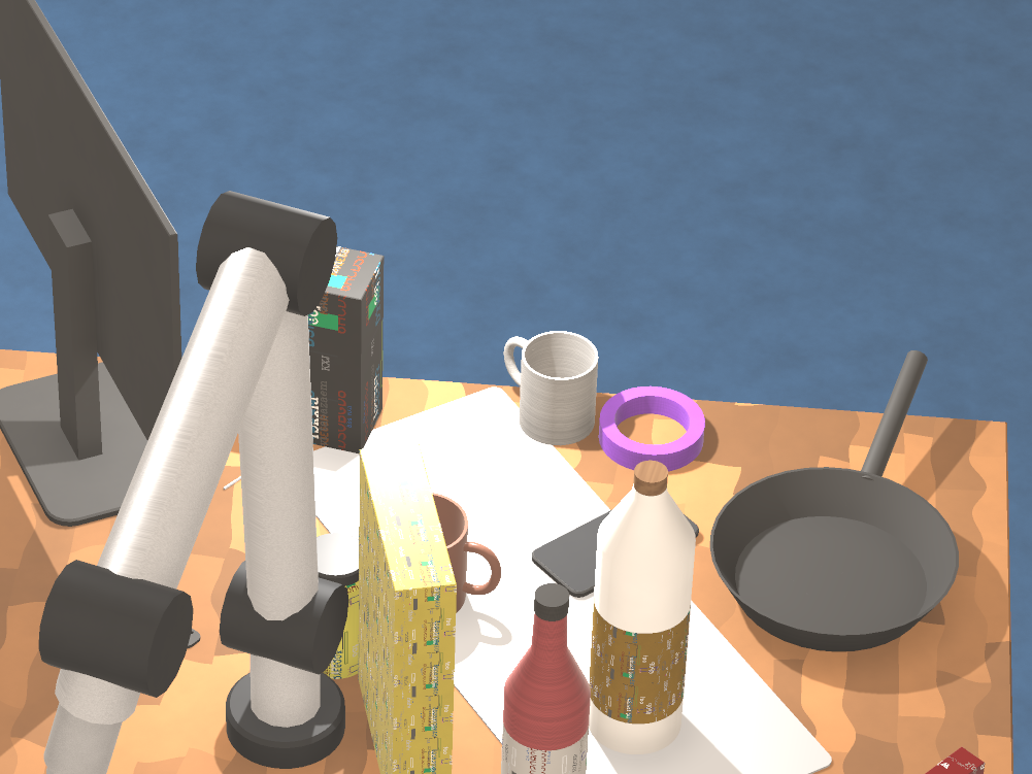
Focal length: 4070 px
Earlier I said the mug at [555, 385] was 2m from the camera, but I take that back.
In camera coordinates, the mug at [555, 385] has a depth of 4.04m.
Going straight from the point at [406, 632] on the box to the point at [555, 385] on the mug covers 0.57m.
